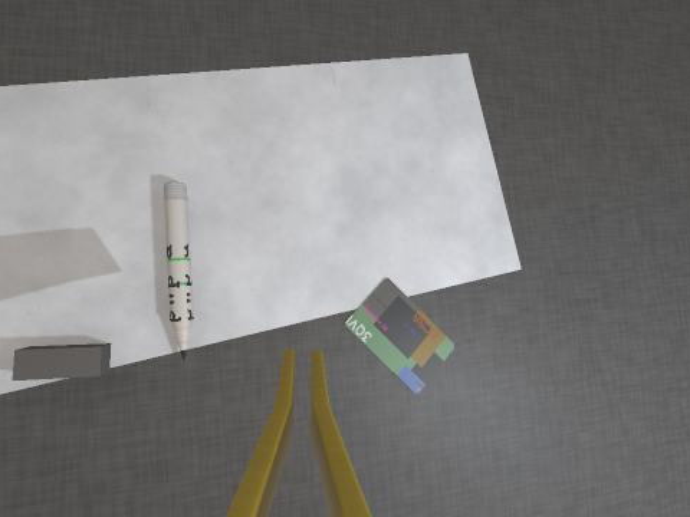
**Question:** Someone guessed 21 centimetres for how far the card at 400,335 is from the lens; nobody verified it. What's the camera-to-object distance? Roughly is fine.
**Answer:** Roughly 28 centimetres from the viewpoint.

